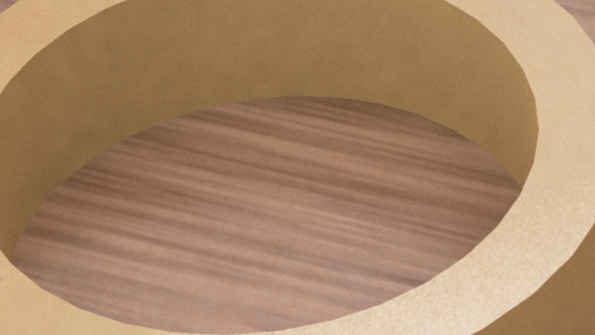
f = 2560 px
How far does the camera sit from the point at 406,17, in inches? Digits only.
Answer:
14.5
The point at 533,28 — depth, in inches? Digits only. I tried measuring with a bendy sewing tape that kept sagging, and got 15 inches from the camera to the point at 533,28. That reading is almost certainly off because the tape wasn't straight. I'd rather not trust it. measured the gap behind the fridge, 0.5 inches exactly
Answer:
14
